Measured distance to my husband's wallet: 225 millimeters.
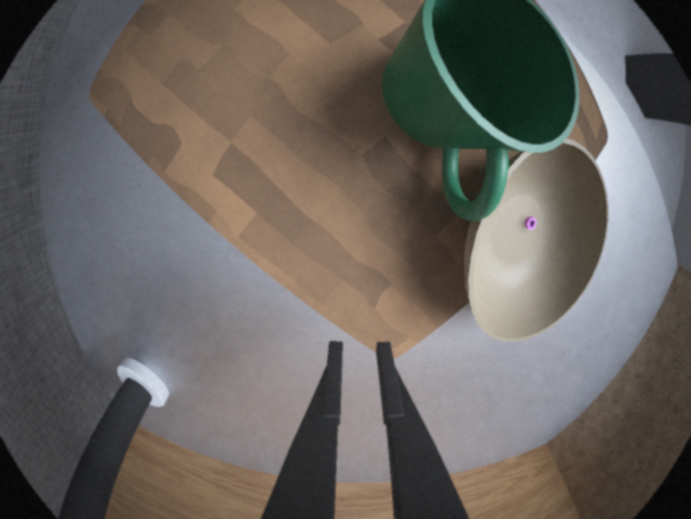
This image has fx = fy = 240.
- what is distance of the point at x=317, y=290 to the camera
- I'd say 180 millimeters.
